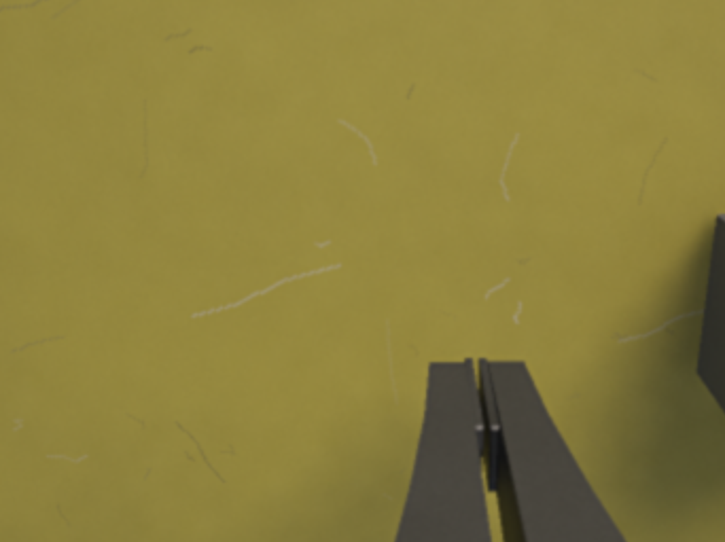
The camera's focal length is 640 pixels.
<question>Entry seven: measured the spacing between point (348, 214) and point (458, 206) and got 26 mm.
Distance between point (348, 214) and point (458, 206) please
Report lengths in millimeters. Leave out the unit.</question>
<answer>26</answer>
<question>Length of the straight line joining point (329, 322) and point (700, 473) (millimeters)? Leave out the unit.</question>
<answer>110</answer>
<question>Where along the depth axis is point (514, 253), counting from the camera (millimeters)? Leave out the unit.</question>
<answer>152</answer>
